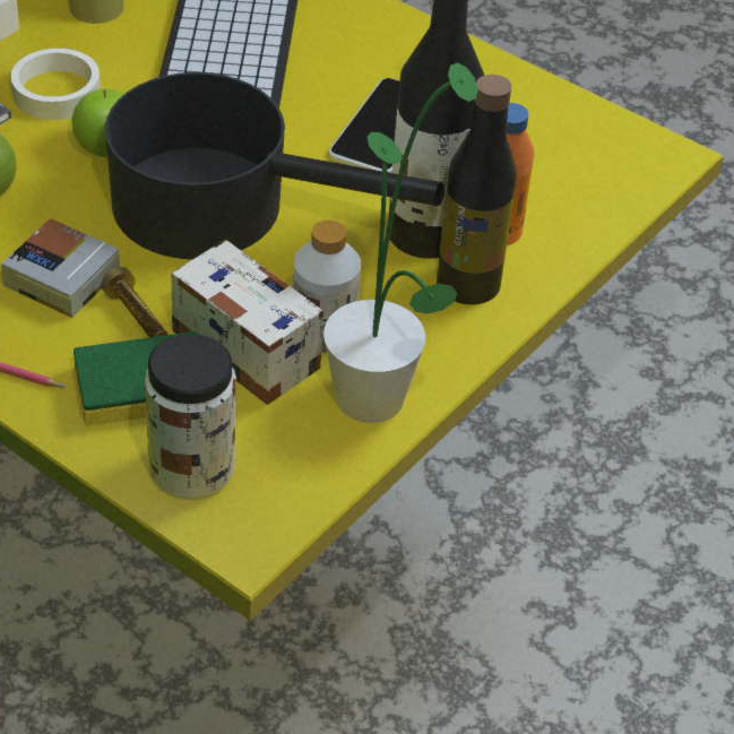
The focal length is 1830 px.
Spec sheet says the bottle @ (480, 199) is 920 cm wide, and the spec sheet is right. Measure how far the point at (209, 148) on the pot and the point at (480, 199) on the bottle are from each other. 35 cm.
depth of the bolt 167 cm.
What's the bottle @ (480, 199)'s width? I think there's been a mix-up: it looks like 6 cm, not 920 cm.
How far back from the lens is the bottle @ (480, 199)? 160 cm.
